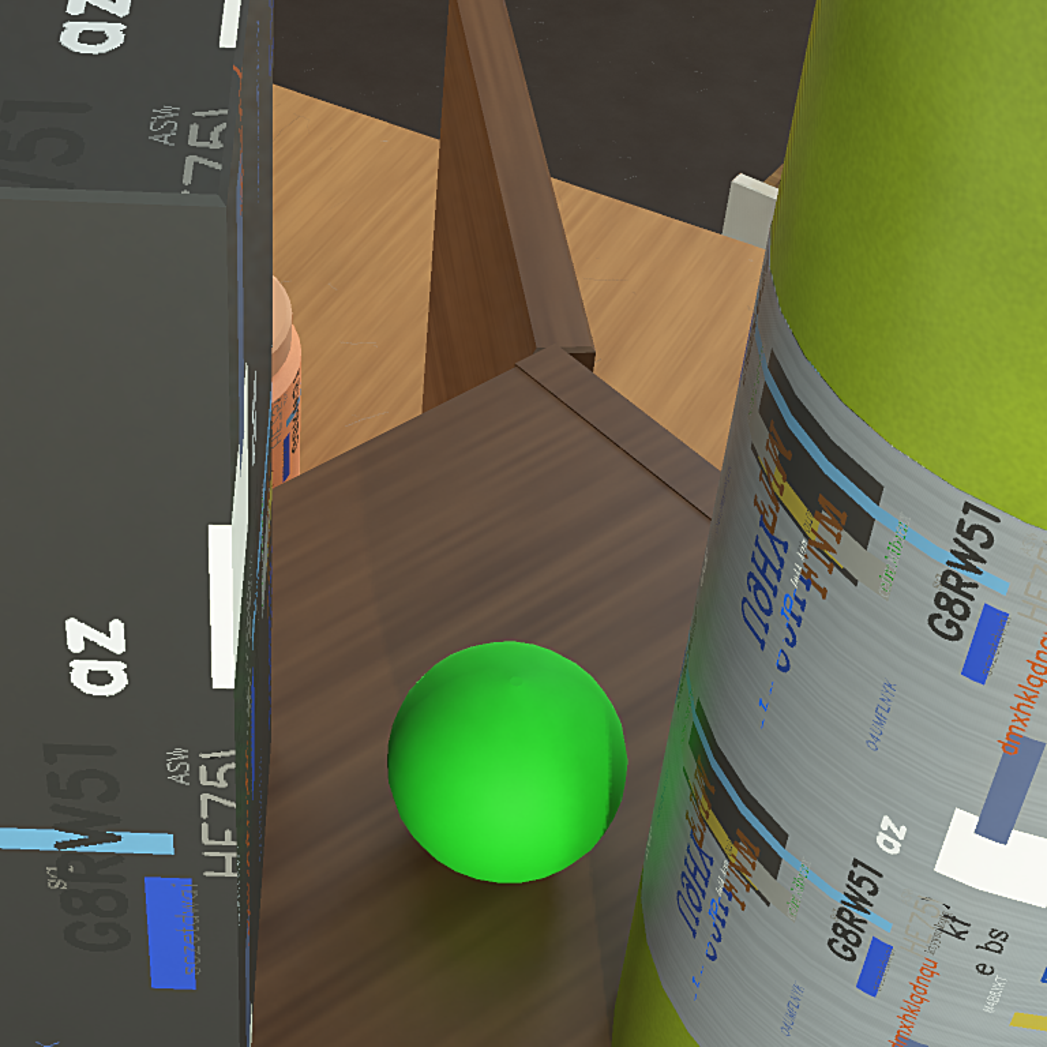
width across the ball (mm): 39
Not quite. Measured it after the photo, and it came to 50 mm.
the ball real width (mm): 50
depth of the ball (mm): 436
